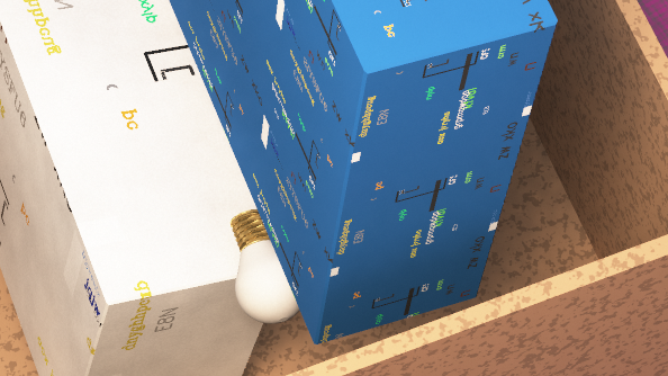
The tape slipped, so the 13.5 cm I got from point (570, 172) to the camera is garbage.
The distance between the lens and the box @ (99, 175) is 78.8 cm.
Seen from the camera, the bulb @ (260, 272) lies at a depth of 76.4 cm.
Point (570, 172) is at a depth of 88.4 cm.
